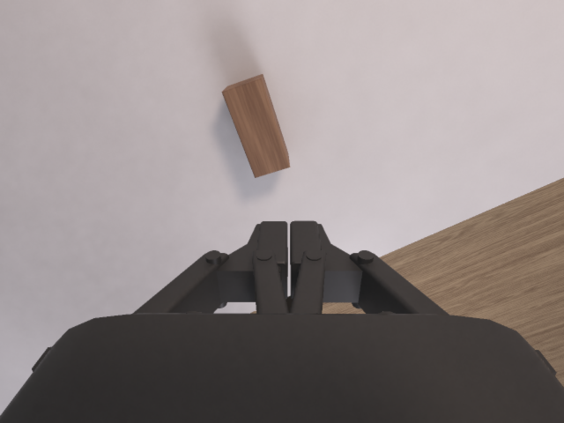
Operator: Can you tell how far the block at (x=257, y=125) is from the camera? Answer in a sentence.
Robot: The block at (x=257, y=125) is at a depth of 0.202 m.
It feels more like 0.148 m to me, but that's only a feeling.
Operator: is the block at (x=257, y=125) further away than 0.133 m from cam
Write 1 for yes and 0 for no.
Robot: 1
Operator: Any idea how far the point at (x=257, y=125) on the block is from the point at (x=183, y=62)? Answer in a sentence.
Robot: Measured point to point, the point at (x=257, y=125) on the block and the point at (x=183, y=62) are 0.067 m apart.
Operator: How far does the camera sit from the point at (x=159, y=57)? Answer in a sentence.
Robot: Along the camera's viewing axis, the point at (x=159, y=57) is 0.21 m out.
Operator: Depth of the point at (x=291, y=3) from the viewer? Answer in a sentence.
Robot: The point at (x=291, y=3) has a depth from the camera of 0.197 m.
